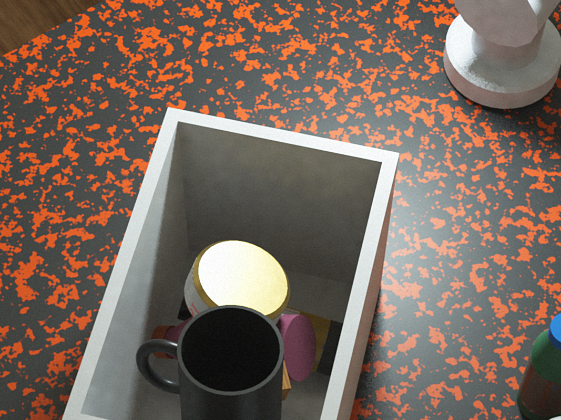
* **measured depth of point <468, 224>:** 5 feet
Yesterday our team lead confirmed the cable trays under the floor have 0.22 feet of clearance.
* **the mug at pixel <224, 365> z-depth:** 4 feet
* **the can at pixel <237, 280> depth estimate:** 4 feet
